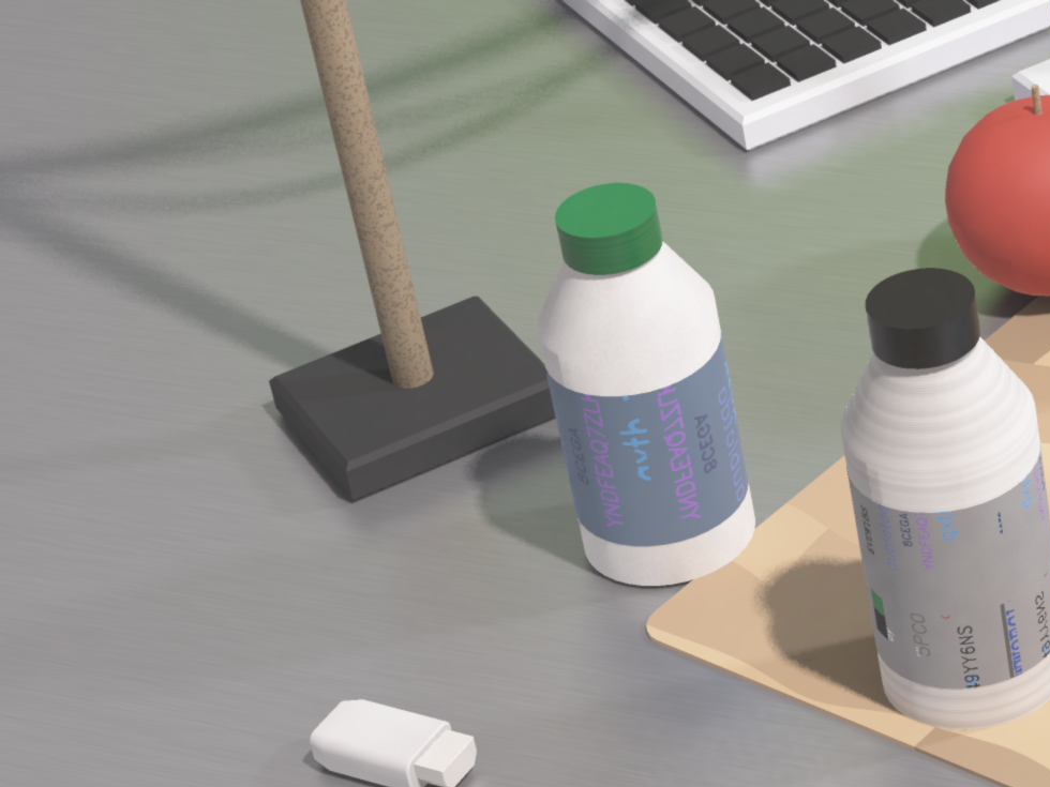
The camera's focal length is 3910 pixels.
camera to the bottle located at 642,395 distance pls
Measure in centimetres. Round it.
Looks like 115 cm.
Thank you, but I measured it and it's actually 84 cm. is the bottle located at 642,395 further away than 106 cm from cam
no
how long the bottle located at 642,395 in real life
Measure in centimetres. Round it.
9 cm.
